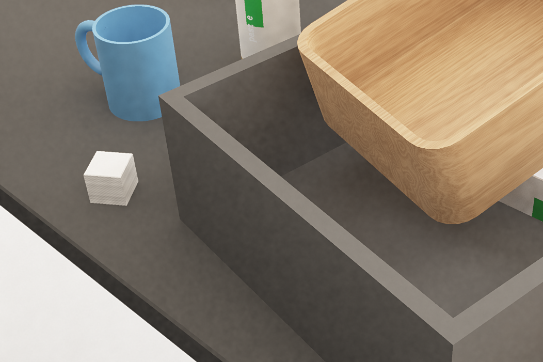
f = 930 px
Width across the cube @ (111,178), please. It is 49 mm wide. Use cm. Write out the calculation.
Real size = 4.9 cm (as stated)
Answer: 4.9 cm
